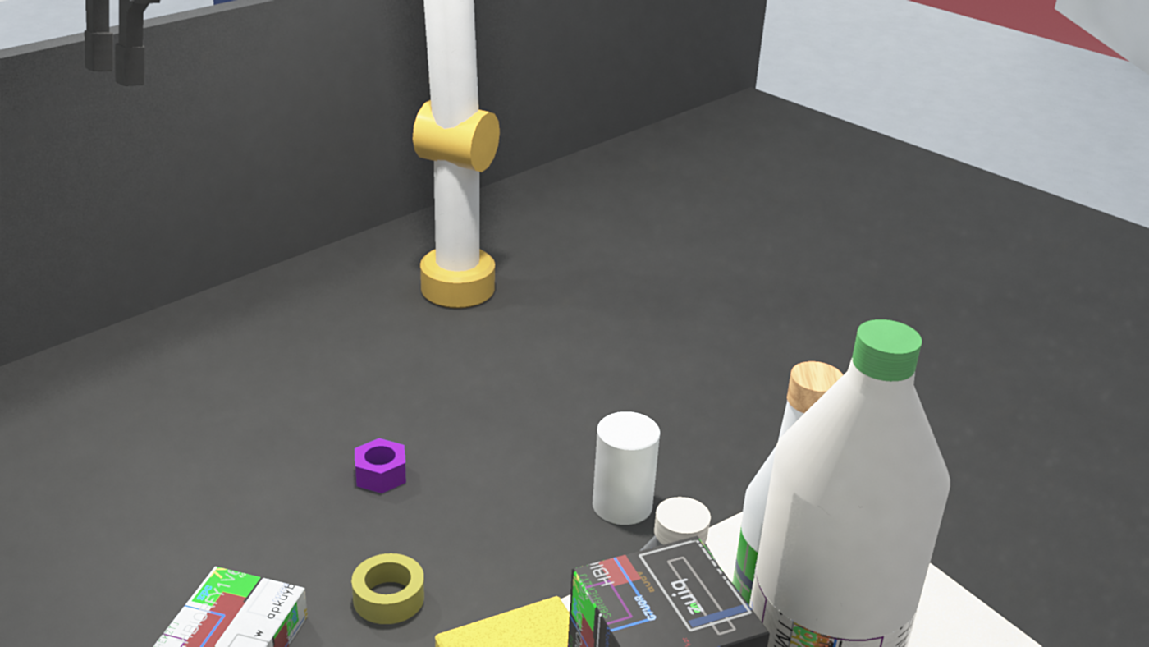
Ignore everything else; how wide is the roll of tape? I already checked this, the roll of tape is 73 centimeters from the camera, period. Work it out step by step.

Depth ≈ 73.0 cm, as given
Endpoints: (352, 588), (423, 588)
Apparent size = 423 − 352 = 71 px
Focal length ≈ 1210 px
Actual size = depth × apparent size ÷ focal length = 73.0 × 71 ÷ 1210 = 4.3 cm
